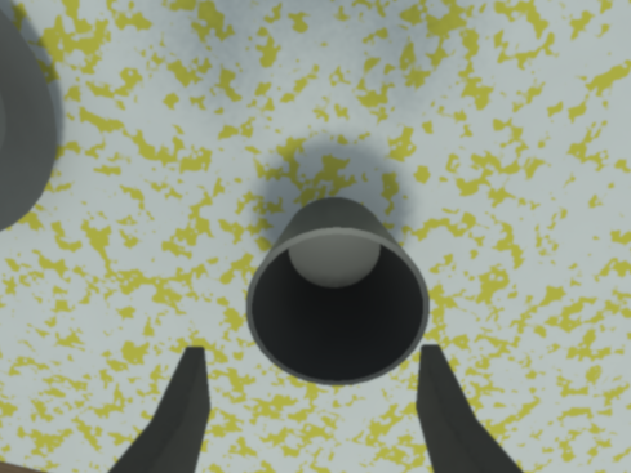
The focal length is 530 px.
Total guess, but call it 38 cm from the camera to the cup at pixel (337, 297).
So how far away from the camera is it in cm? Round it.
32 cm
